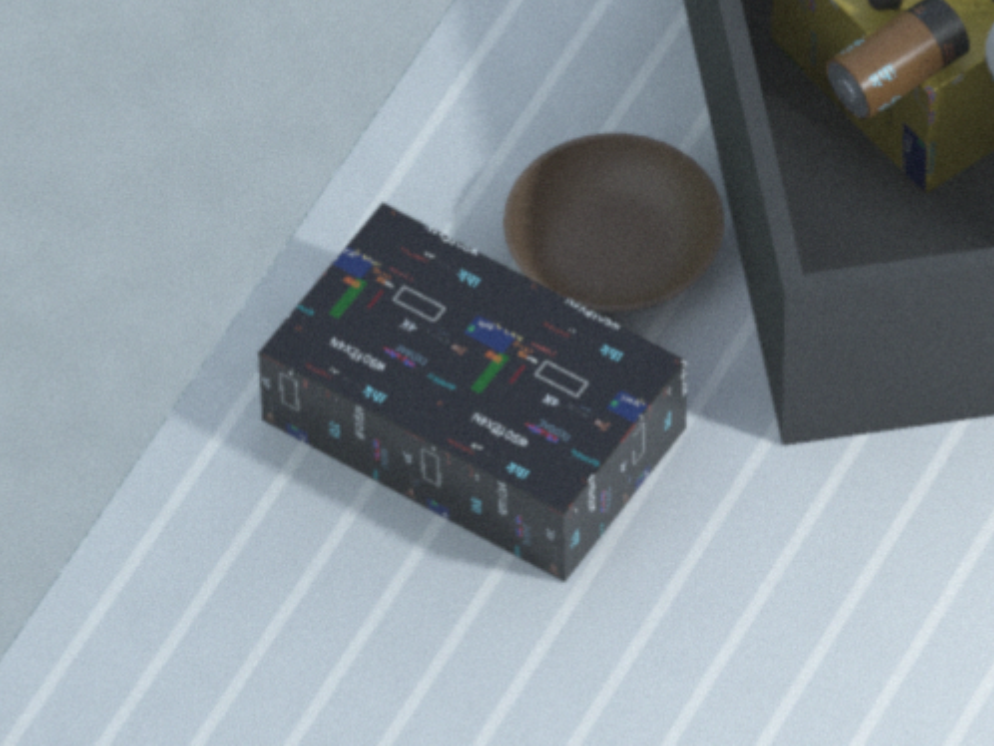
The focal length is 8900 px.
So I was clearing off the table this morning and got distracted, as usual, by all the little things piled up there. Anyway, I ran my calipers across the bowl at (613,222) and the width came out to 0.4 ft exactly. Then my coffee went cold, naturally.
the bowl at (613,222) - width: 0.4 ft
